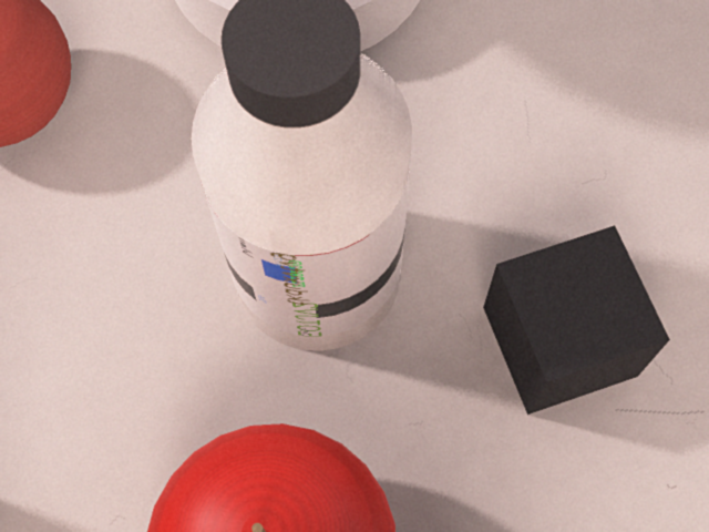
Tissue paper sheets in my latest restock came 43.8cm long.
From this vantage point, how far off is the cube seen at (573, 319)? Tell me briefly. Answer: 30.1cm, roughly.
